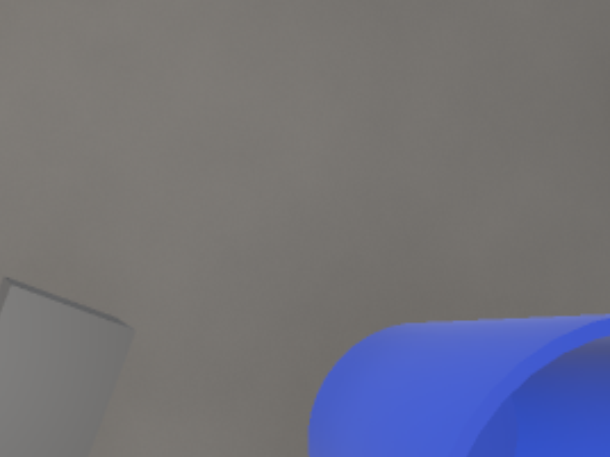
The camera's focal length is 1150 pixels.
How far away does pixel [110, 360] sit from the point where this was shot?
~9.7 inches
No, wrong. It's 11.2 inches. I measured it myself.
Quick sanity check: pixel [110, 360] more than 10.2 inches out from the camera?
yes
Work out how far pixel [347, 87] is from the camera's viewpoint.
~13.2 inches
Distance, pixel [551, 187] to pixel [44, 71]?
~6.1 inches
